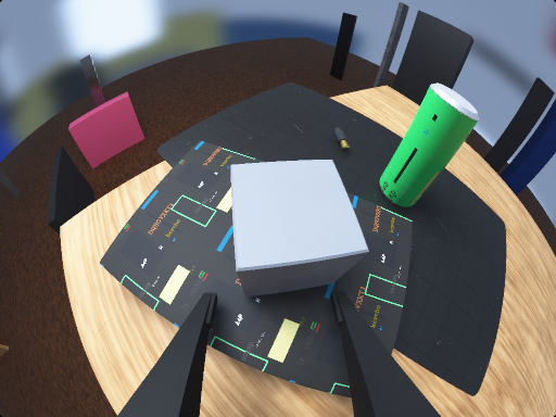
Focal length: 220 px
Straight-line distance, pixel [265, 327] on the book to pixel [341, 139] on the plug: 232 millimeters.
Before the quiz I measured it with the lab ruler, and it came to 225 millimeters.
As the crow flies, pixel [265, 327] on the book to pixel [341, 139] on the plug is 225 millimeters.
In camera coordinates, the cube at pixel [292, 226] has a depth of 87 millimeters.
